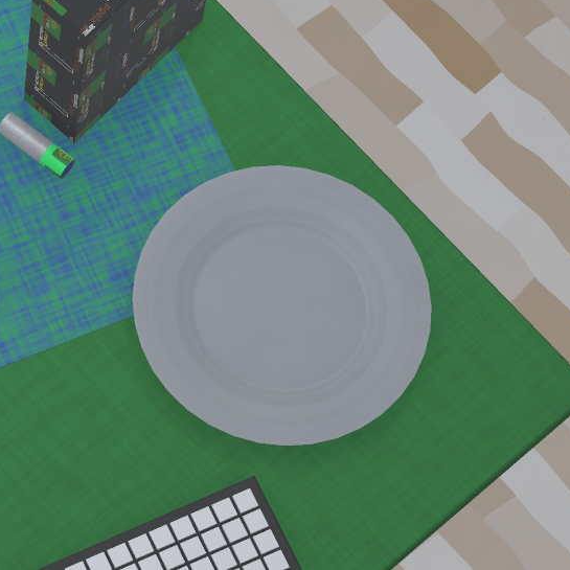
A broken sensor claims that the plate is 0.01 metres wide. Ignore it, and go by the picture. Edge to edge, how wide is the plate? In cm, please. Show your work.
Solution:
Distance from the camera ≈ 268.6 cm
Opposite edges: (178, 201), (386, 409)
Size in the image = √((386 - 178)² + (409 - 201)²) = 294 px
Focal length ≈ 3180 px
Actual size = distance from the camera × size in the image / focal length = 268.6 × 294 / 3180 = 24.8 cm
